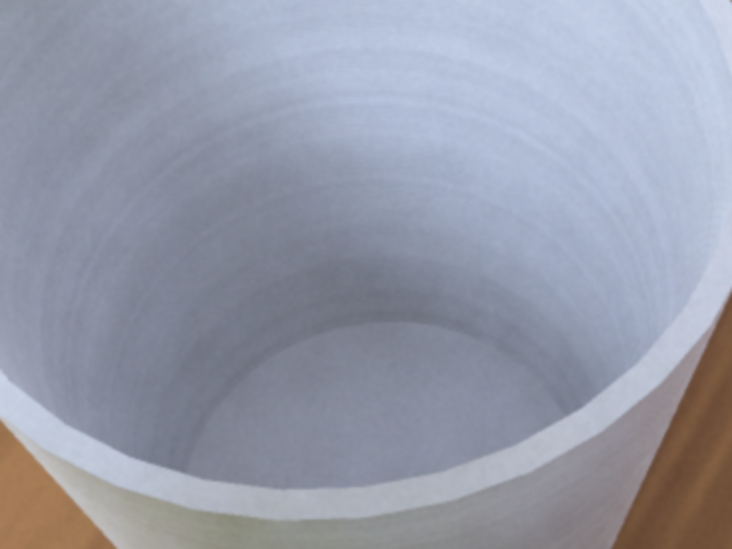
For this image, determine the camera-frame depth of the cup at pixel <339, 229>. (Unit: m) roughly 0.275 metres
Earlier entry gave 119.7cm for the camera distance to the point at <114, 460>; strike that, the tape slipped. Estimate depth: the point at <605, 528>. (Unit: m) roughly 0.224 metres
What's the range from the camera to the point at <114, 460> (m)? roughly 0.183 metres
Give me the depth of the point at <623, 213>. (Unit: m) roughly 0.241 metres
